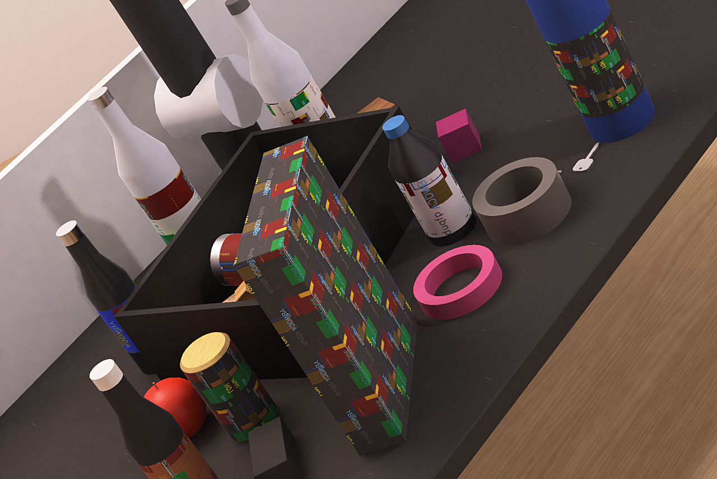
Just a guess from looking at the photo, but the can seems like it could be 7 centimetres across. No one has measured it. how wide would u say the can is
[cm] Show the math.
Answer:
Depth ~ 173.3 cm
Edges: (205, 402), (251, 369)
Apparent size = sqrt((251 - 205)**2 + (402 - 369)**2) = 57 px
Focal length ~ 1500 px
Physical size = depth * apparent size / focal length = 173.3 * 57 / 1500 = 6.6 cm
